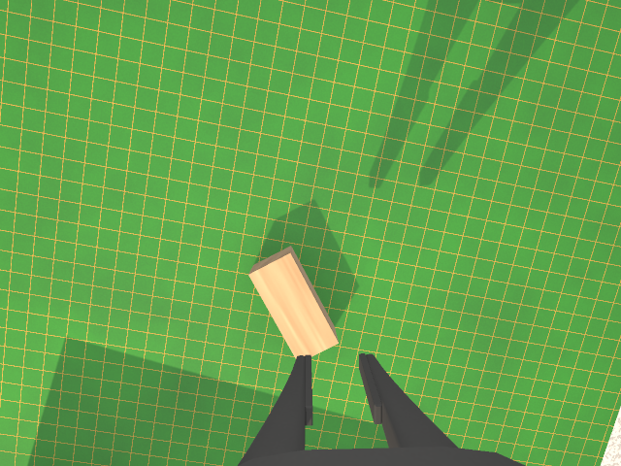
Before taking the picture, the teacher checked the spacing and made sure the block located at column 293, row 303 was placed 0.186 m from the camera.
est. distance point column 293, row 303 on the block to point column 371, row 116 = 0.11 m
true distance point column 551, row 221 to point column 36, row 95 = 0.295 m
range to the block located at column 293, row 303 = 0.186 m
